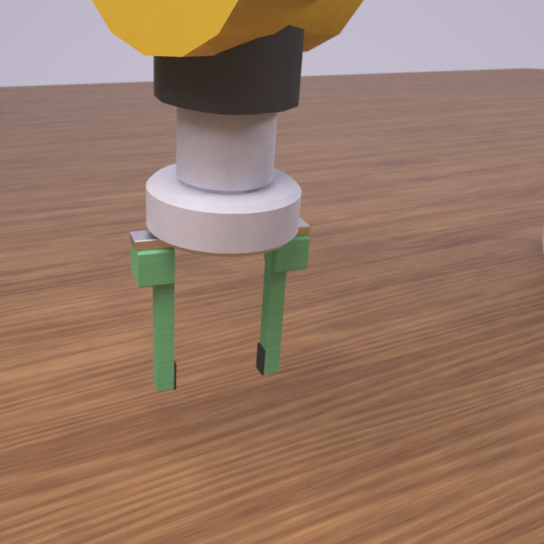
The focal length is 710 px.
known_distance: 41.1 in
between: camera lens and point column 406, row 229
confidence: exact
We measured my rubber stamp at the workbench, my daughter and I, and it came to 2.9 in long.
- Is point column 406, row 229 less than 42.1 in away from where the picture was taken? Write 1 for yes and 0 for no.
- 1
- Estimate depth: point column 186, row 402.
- 21.8 in
